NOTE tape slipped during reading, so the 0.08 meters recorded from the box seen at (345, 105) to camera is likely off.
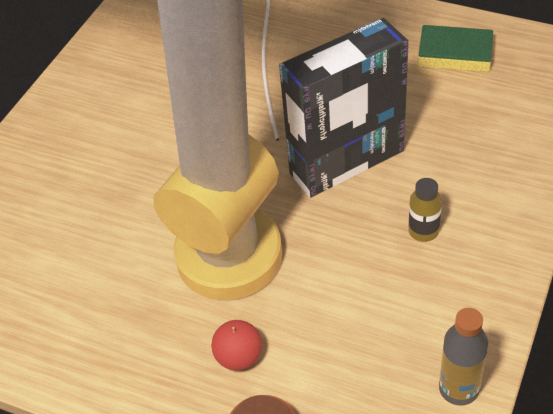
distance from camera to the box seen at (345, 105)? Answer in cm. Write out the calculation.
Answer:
Actual size ≈ 18.1 cm
Opposite edges: (285, 134), (406, 81)
Size in pixels = √((406 − 285)² + (134 − 81)²) = 132 px
Focal length ≈ 950 px
Distance = focal length × actual size ÷ size in pixels = 950 × 18.1 ÷ 132 = 130.3 cm
